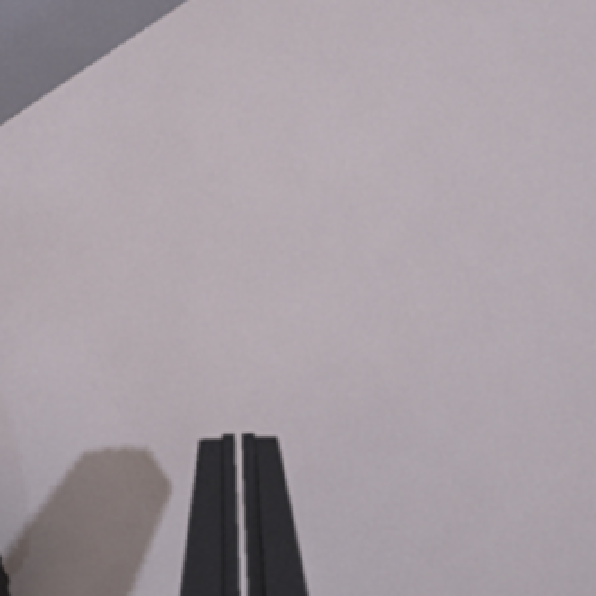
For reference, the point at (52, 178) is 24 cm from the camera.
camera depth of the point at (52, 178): 24 cm.
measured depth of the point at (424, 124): 24.1 cm.
